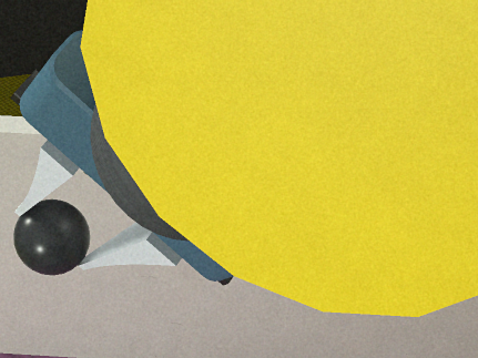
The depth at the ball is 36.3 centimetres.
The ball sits 36.3 centimetres from the camera.
